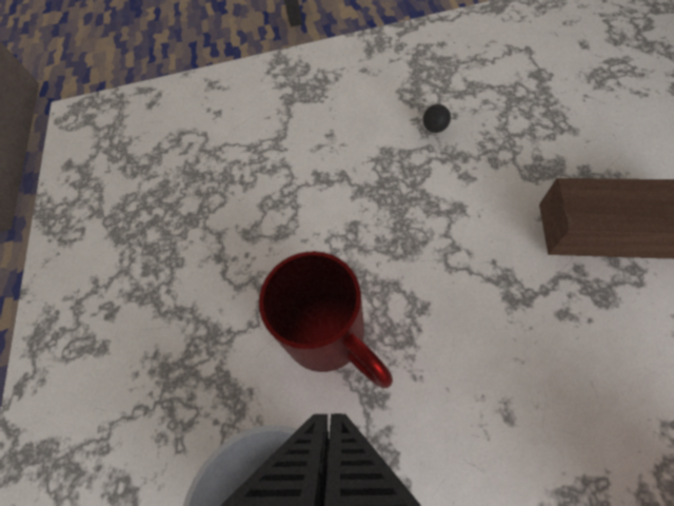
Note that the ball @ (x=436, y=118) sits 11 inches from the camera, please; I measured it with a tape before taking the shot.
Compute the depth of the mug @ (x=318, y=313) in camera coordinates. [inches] 9.3 inches
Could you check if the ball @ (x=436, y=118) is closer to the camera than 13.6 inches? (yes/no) yes
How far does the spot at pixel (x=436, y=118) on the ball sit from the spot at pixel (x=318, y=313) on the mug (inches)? 6.4 inches
